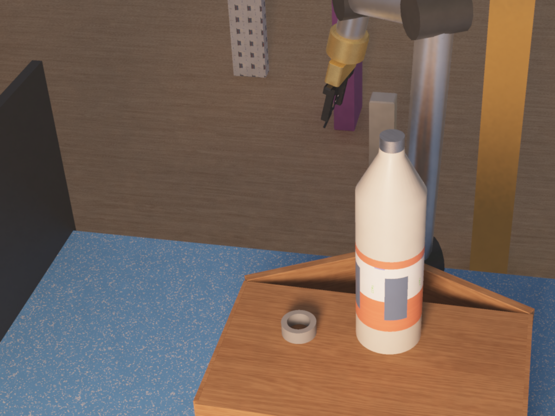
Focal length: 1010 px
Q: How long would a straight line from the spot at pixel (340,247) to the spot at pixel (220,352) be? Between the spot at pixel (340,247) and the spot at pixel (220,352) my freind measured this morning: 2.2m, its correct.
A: 2.2m
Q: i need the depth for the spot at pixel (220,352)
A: 1.37m
